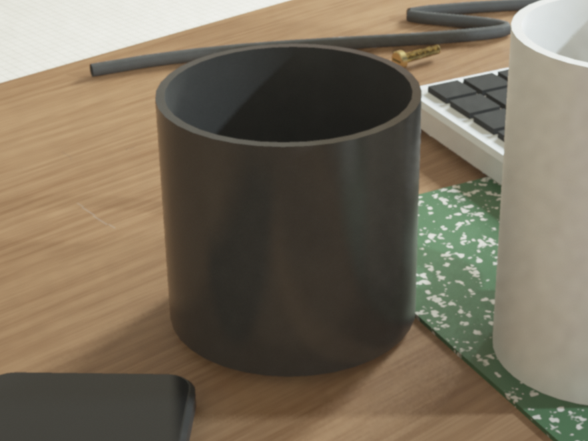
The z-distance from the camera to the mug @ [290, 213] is 421 mm.
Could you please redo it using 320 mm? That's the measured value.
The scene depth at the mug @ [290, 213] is 320 mm.
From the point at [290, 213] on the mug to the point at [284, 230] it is 5 mm.
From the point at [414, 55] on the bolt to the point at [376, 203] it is 210 mm.
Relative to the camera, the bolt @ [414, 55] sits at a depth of 526 mm.
